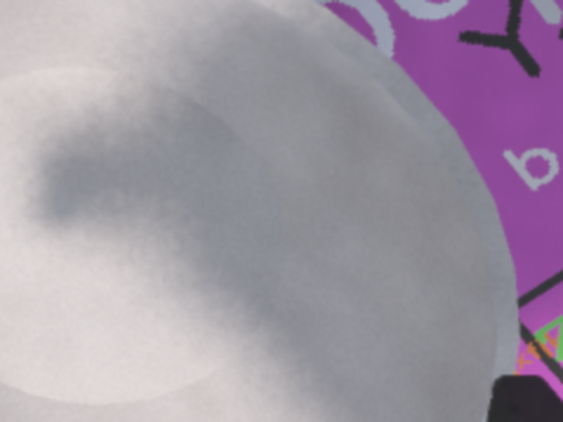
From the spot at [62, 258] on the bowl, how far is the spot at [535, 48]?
approx. 8.7 centimetres
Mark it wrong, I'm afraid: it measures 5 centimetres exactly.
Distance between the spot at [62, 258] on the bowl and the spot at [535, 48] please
5 centimetres
